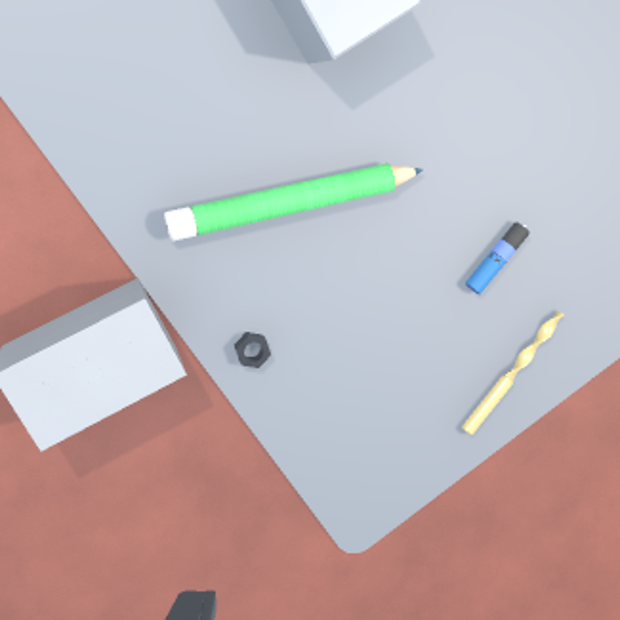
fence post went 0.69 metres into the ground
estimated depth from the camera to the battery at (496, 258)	0.46 metres
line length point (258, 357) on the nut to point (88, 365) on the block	0.1 metres
